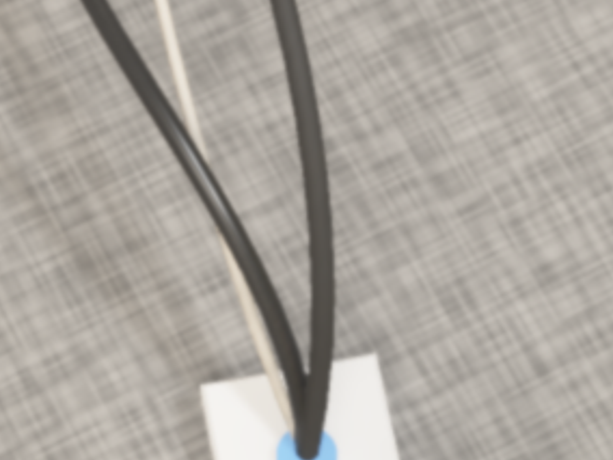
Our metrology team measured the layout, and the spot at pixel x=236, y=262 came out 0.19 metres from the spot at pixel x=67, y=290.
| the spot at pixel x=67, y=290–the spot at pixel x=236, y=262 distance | 0.19 metres. |
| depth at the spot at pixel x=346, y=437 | 1.98 metres. |
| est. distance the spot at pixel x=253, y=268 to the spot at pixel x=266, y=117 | 0.23 metres. |
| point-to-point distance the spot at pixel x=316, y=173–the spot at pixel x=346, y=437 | 0.2 metres. |
